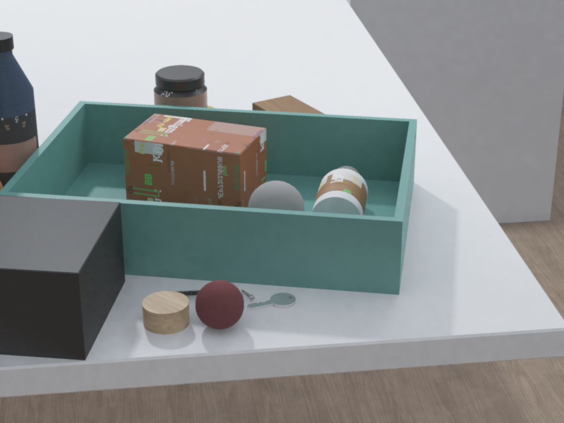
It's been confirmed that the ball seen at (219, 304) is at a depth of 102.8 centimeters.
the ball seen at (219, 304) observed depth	102.8 centimeters
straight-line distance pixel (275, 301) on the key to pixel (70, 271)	20.5 centimeters
